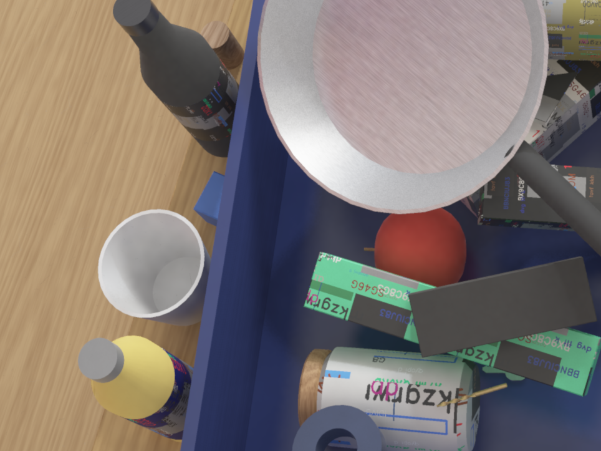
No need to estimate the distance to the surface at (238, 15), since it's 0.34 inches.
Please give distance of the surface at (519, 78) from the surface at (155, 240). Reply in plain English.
Just about 13.5 inches.

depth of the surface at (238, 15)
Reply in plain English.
It looks closer to 47.5 inches, so I'd double-check that 0.34 inches.

